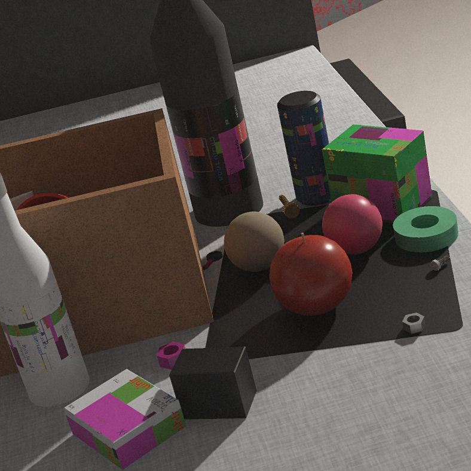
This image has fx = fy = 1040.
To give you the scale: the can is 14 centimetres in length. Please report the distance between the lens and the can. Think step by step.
Physical span: about 14.0 cm (from the question)
Endpoints: (296, 91), (319, 204)
Span in the image = sqrt((319 - 296)^2 + (204 - 91)^2) = 115 px
Depth = focal length * physical span / span in the image = 1040 * 14.0 / 115 = 126.6 cm
